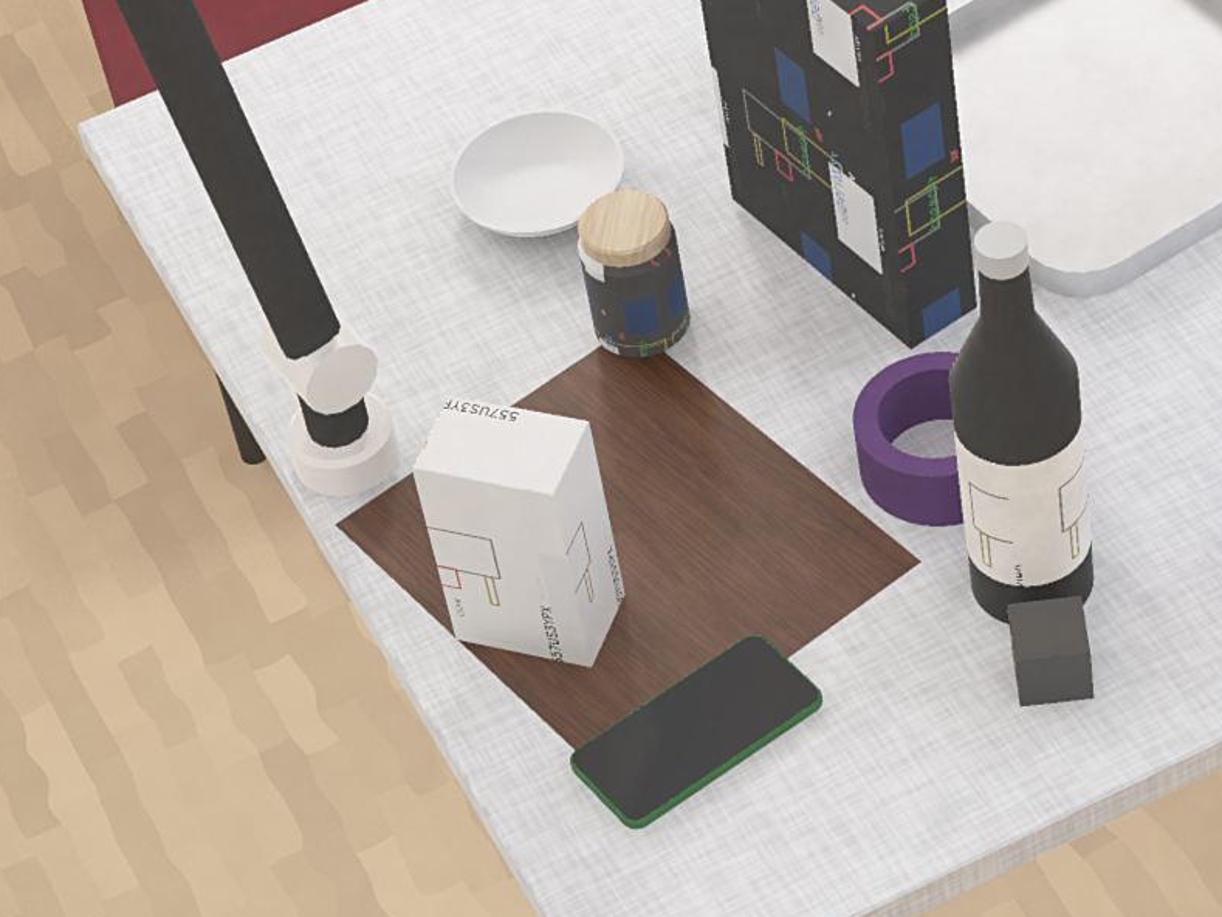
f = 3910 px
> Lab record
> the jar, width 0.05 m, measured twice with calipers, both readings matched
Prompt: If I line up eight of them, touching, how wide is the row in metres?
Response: 0.4

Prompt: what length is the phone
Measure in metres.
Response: 0.12

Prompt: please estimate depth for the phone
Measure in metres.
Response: 1.86

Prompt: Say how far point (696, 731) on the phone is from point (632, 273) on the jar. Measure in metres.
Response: 0.26

